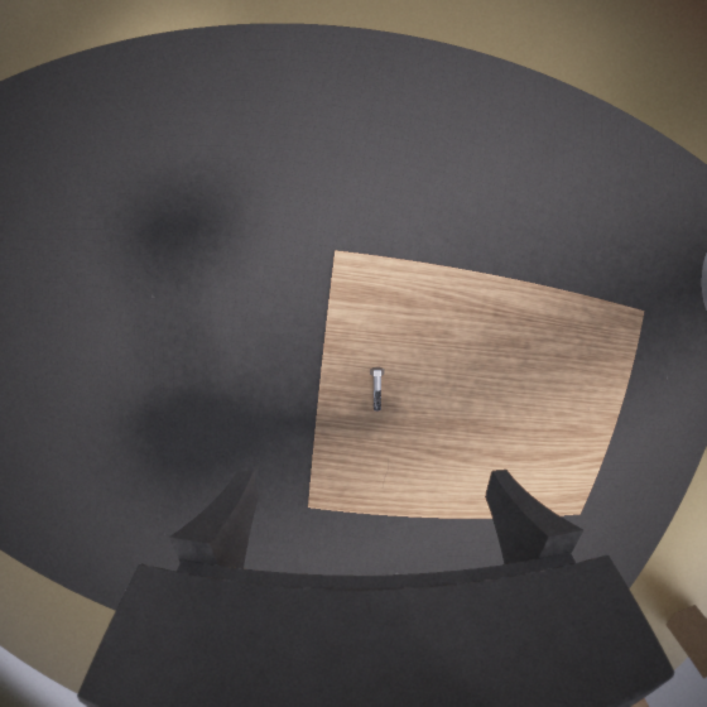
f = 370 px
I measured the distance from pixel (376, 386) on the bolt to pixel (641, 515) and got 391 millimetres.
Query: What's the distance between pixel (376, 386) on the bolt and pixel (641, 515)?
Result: 391 millimetres
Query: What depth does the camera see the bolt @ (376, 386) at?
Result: 275 millimetres
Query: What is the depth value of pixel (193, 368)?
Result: 283 millimetres
